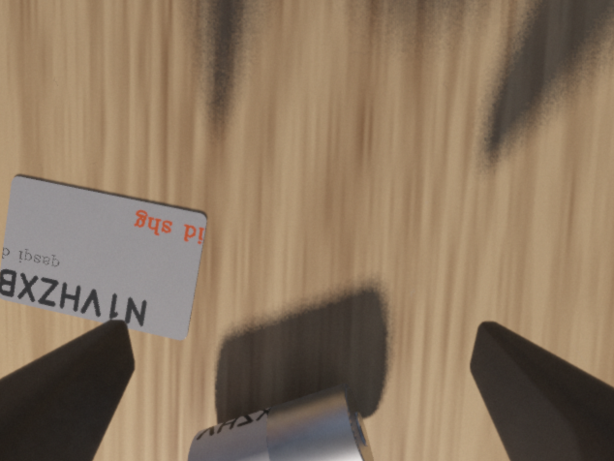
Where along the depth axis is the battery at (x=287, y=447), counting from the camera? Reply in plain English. The battery at (x=287, y=447) sits about 130 millimeters away.
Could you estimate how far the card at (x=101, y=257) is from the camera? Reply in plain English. Estimated at 161 millimeters.
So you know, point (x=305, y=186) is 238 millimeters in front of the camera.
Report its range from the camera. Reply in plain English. 238 millimeters.
